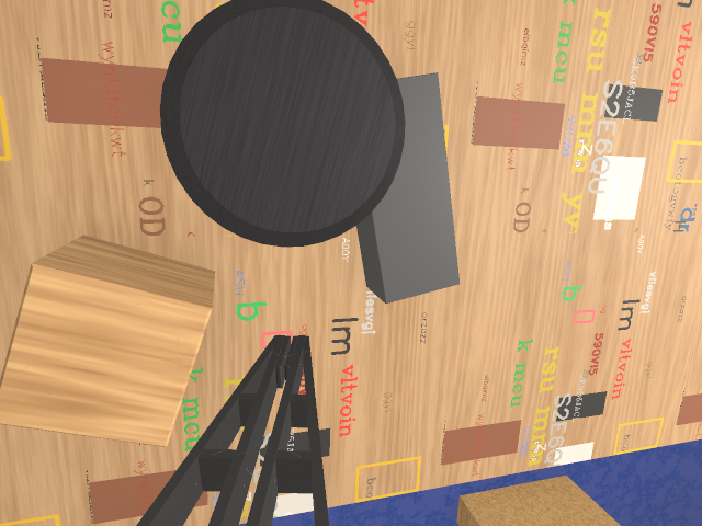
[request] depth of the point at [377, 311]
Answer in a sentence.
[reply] The point at [377, 311] sits 25.6 centimetres from the camera.
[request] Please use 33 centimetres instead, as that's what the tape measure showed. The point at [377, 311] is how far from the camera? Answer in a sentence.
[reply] Measured from the camera, the point at [377, 311] is 33 centimetres away.
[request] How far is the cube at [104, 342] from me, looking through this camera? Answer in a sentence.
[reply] The camera is separated from the cube at [104, 342] by 20.6 centimetres.
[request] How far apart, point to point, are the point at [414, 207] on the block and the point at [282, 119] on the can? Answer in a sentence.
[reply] Going straight from the point at [414, 207] on the block to the point at [282, 119] on the can covers 16.8 centimetres.
